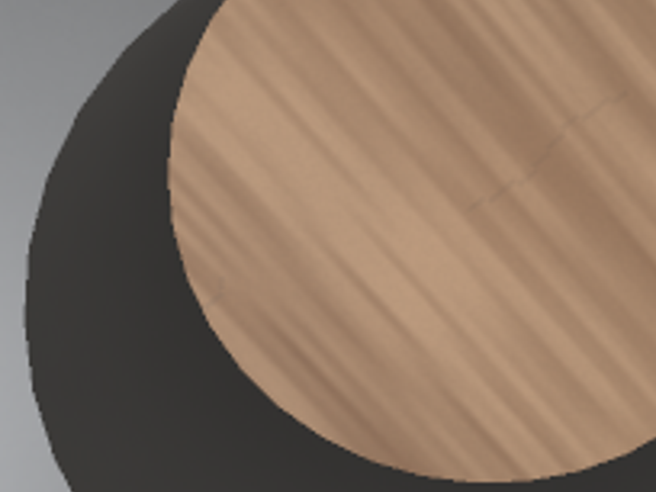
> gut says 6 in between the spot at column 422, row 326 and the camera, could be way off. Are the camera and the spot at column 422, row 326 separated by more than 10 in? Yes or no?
no
